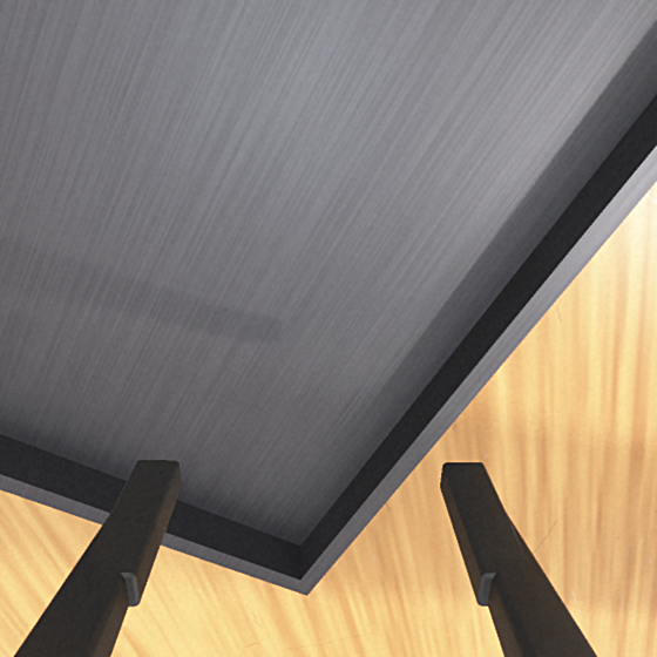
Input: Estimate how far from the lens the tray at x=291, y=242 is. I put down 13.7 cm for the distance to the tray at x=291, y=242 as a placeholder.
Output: The depth is 14.9 cm.
